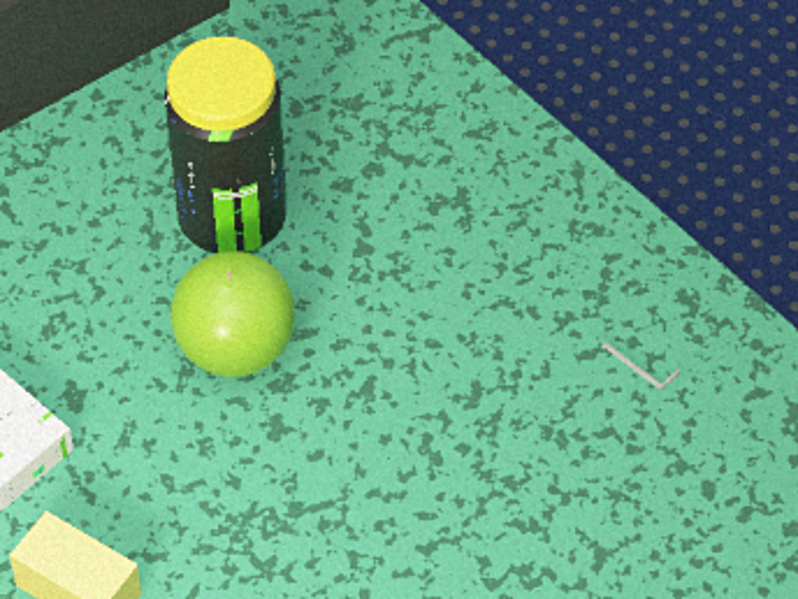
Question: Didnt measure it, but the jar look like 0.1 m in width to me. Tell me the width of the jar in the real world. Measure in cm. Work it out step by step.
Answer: Depth ≈ 191.9 cm
Edge pixels: (170, 149), (282, 141)
Apparent size = √((282 - 170)² + (149 - 141)²) = 112 px
Focal length ≈ 2940 px
Actual size = depth × apparent size / focal length = 191.9 × 112 / 2940 = 7.3 cm
